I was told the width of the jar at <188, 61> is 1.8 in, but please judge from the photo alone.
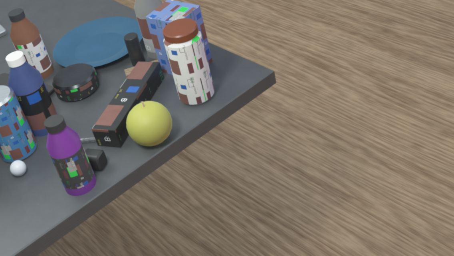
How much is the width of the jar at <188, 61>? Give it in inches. 2.5
